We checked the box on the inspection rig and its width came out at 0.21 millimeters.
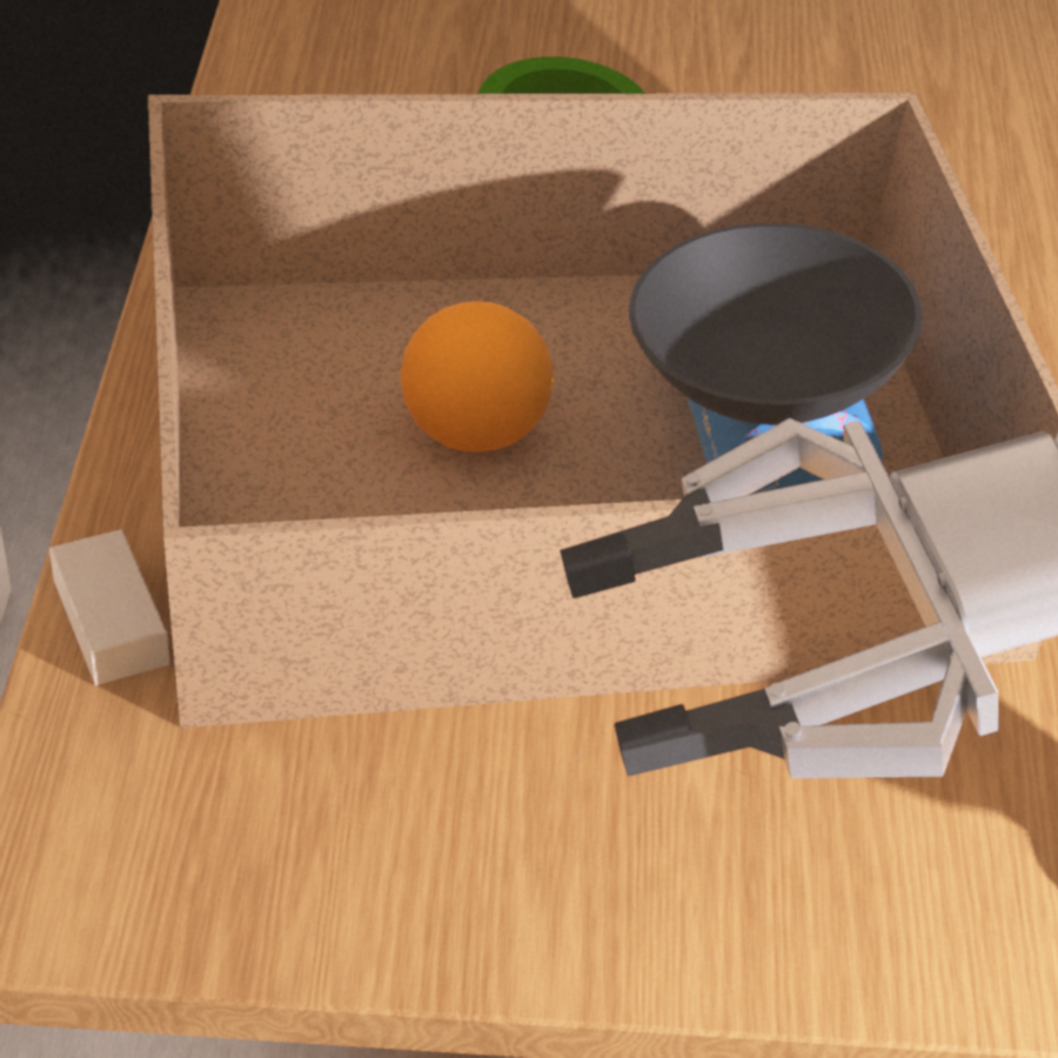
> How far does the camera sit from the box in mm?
About 859 millimeters.
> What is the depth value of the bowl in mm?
About 953 millimeters from the camera.
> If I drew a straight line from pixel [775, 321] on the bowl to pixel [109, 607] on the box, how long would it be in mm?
339 millimeters
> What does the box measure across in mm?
That 0.21 millimeters doesn't fit this picture. I'd estimate 35 millimeters.
